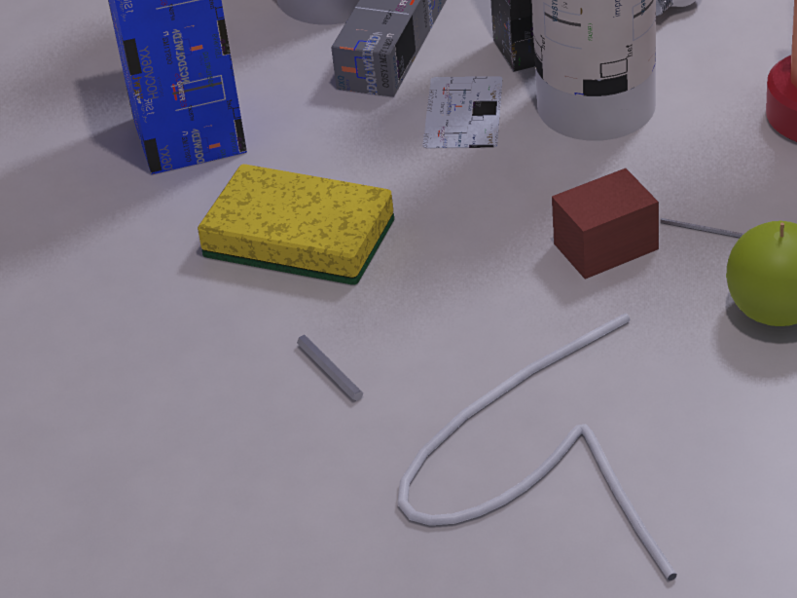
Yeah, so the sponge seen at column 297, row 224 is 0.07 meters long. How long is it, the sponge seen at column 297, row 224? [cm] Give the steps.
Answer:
Real span ~ 7.0 cm (from the question)
So the length is 7.0 cm.
